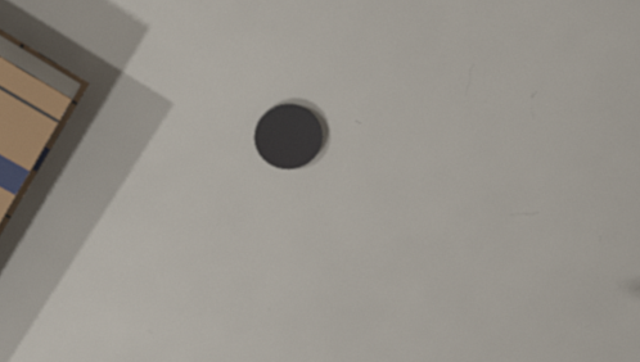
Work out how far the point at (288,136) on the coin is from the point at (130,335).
approximately 3.7 inches
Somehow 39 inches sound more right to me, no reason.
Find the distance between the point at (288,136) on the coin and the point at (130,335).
approximately 3.7 inches
